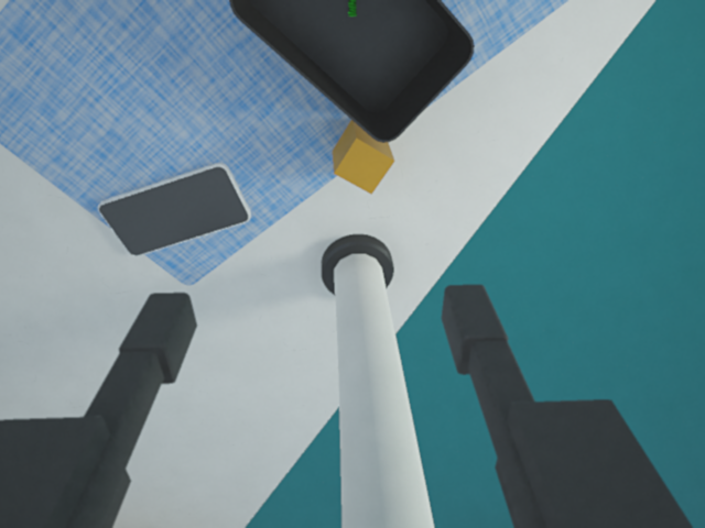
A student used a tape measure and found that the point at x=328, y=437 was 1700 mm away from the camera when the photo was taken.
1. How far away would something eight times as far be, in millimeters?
13600
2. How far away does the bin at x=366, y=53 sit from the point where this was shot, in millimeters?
365
